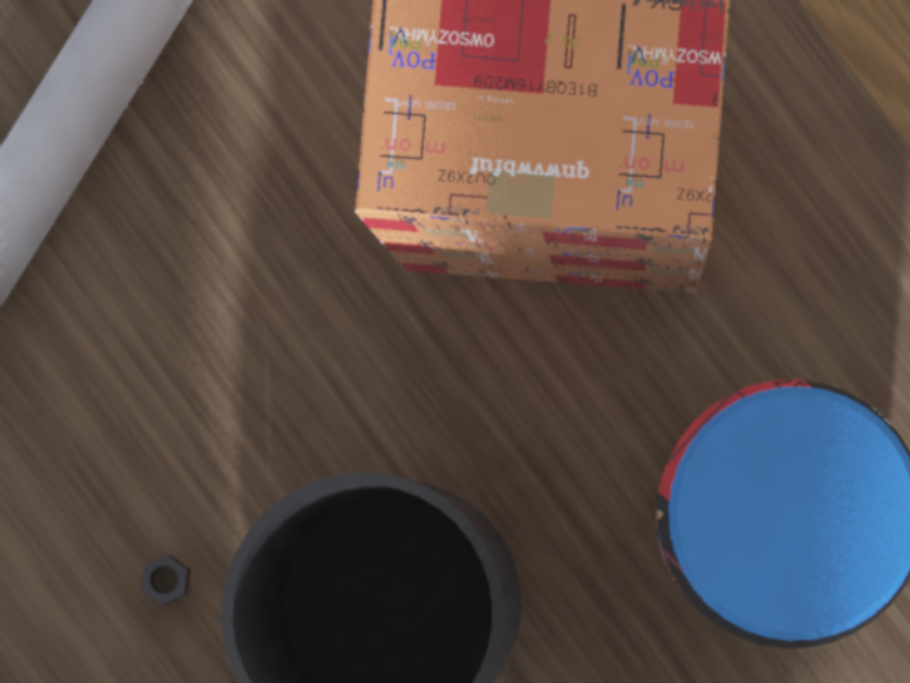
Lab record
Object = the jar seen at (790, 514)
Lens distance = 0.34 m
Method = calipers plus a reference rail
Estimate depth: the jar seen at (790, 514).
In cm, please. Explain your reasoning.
Distance = 34.0 cm, as given
Answer: 34.0 cm
